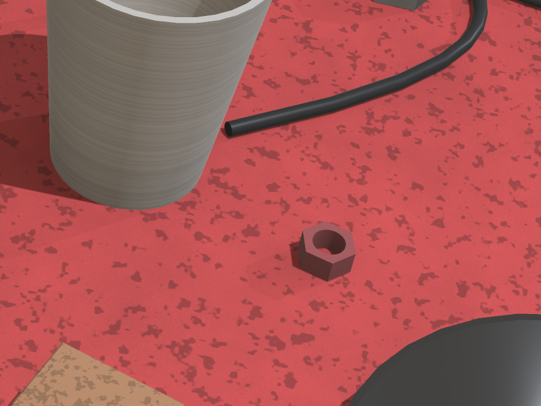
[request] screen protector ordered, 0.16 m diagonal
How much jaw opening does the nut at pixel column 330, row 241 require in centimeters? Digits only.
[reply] 2.2
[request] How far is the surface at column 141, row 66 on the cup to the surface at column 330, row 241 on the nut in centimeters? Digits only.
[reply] 11.3
